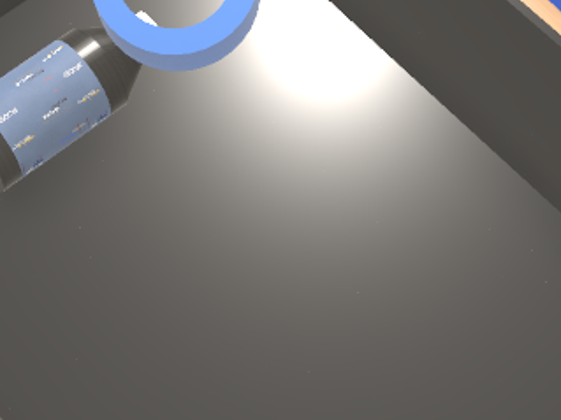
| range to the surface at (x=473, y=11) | 1.26 m. |
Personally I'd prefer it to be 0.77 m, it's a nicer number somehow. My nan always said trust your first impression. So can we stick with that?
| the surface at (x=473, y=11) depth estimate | 1.26 m. |
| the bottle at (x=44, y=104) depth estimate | 1.32 m. |
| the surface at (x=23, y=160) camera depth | 1.32 m. |
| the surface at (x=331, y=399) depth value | 1.27 m. |
